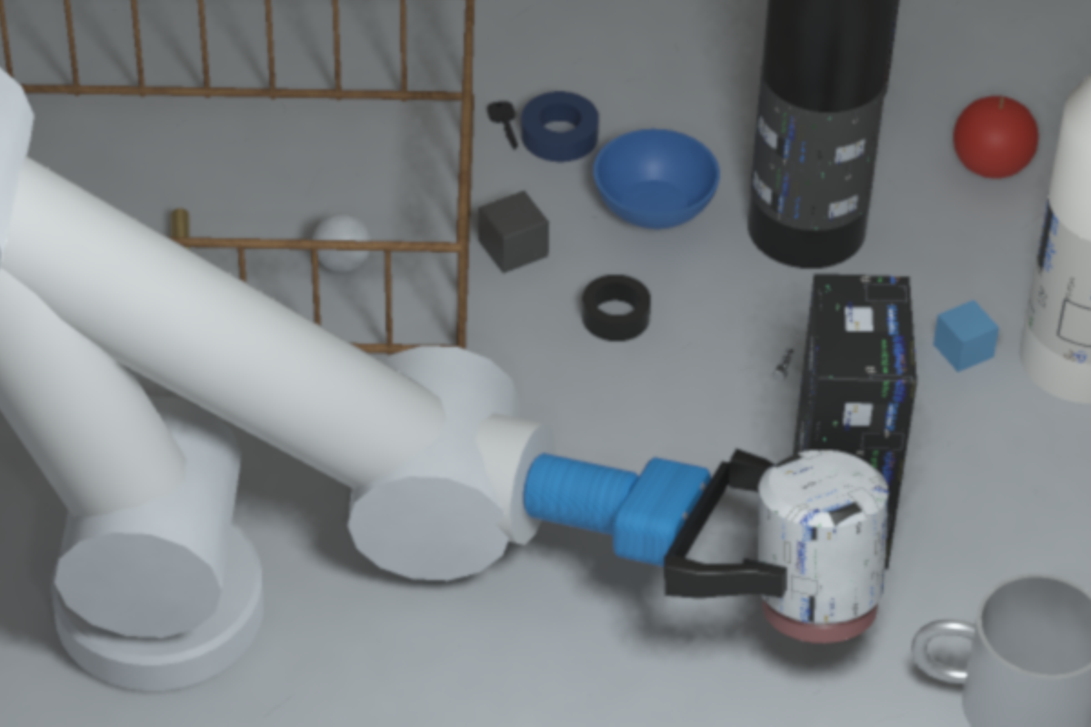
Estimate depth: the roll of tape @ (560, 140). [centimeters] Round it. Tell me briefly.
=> 238 cm.
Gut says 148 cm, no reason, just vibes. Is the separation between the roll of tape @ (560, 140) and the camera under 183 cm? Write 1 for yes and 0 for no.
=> 0
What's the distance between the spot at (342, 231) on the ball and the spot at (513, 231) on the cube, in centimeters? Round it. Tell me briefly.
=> 12 cm or so.
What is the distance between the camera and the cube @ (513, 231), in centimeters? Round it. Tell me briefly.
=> It's about 228 cm away.
